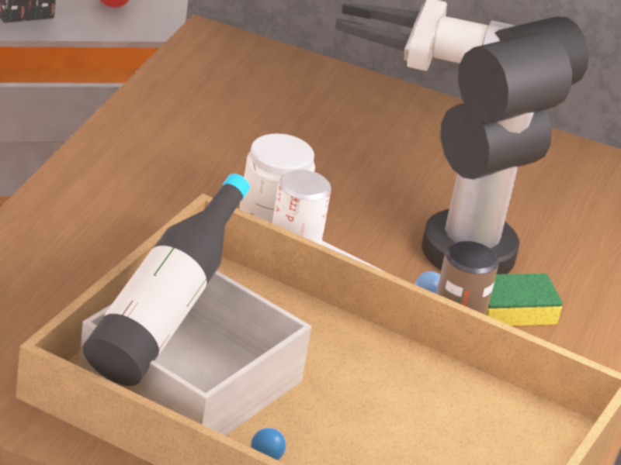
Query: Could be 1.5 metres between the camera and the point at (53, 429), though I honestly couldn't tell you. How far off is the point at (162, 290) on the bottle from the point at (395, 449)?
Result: 0.3 metres.
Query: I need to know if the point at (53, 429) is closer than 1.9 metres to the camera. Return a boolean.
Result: False
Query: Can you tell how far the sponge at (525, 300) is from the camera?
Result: 2.5 metres.
